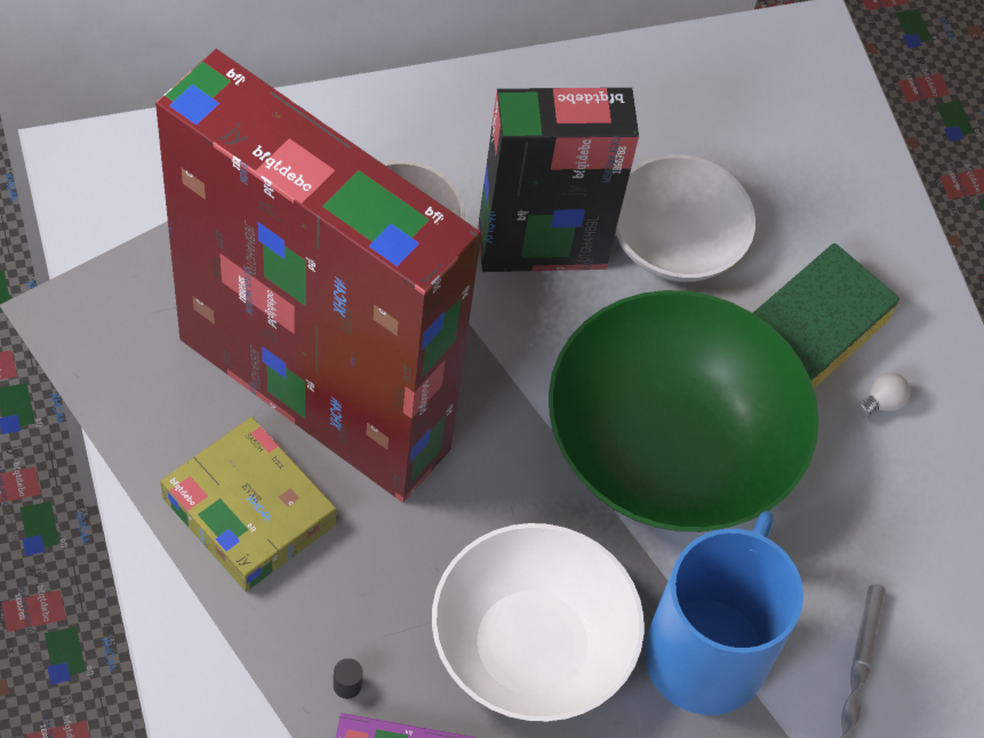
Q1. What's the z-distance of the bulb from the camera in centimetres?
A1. 140 centimeters

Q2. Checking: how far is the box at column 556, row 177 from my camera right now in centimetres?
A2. 134 centimeters

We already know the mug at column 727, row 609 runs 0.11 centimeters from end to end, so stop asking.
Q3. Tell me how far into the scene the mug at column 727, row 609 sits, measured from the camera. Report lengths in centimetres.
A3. 133 centimeters

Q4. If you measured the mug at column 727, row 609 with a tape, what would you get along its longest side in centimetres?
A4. Roughly 13 centimeters. The 0.11 centimeters figure must have the wrong number or unit.

